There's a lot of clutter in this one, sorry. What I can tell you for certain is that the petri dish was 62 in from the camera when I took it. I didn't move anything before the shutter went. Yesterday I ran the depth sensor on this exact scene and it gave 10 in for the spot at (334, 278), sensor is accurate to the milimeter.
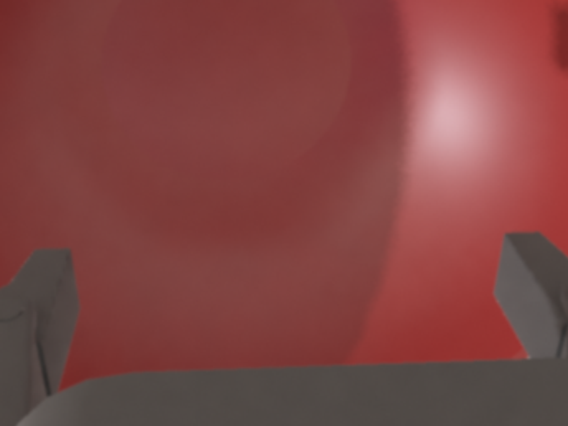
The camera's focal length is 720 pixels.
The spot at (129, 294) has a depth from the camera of 10 in.
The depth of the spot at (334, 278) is 10 in.
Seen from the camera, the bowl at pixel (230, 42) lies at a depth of 9 in.
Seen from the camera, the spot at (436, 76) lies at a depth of 9 in.
